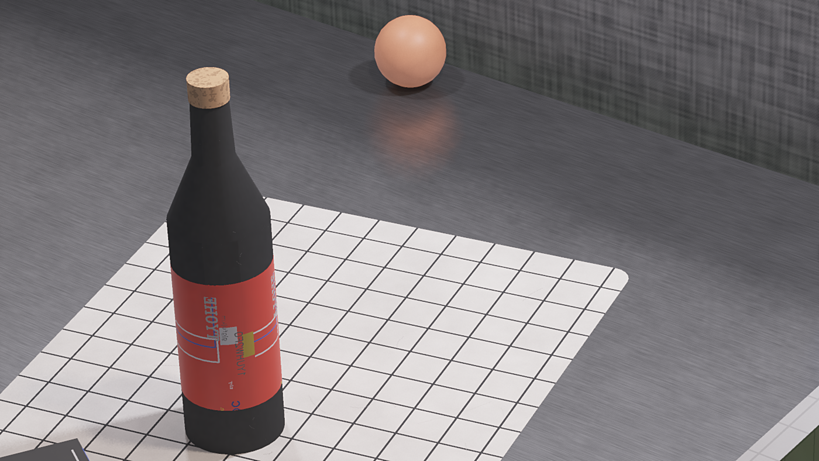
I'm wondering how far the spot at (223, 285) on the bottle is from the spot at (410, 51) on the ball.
0.56 metres
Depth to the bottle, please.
2.32 metres
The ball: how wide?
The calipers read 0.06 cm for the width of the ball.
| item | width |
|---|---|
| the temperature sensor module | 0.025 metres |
That 0.06 cm doesn't fit this picture. I'd estimate 0.06 metres.
